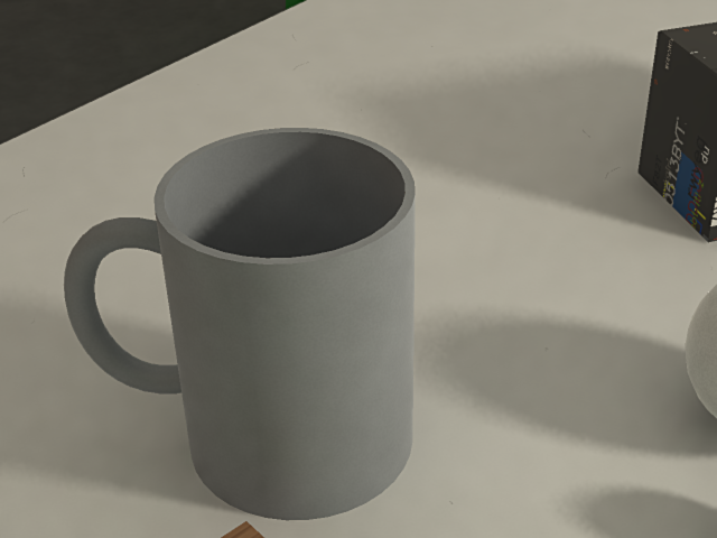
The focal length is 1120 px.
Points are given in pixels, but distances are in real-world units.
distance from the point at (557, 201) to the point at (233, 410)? About 23.4 cm
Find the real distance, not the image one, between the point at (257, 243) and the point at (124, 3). About 204.1 cm
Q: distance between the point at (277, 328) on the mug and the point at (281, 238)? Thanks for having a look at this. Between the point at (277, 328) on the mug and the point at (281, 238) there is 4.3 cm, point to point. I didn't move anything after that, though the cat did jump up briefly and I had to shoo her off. 4.3 cm
